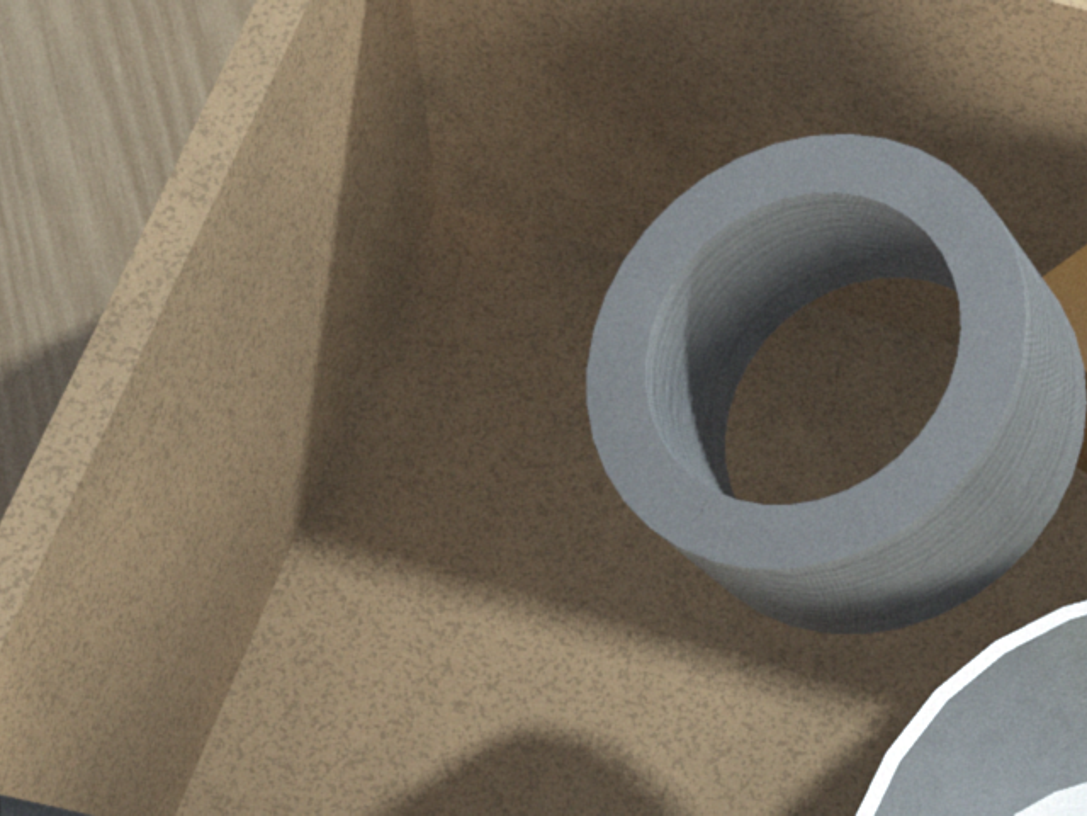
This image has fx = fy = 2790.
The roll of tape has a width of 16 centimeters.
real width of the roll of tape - 16 centimeters.
